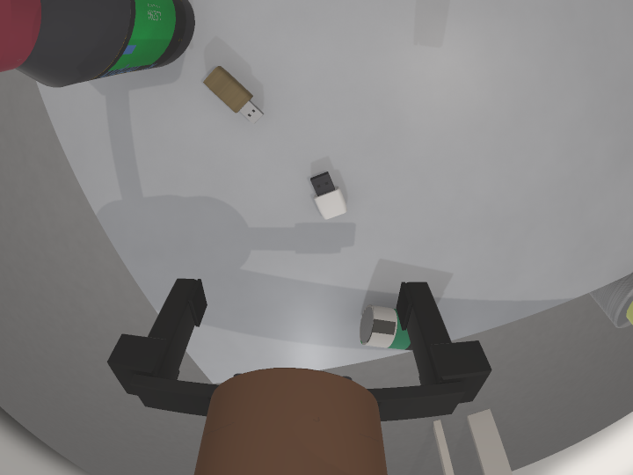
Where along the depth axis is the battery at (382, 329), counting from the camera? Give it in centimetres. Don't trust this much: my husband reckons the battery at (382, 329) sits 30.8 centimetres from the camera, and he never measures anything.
Roughly 24 cm
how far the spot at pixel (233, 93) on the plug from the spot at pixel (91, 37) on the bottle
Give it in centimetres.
Roughly 9.6 cm
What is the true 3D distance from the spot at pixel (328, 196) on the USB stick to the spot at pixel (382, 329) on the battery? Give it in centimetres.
Roughly 11 cm
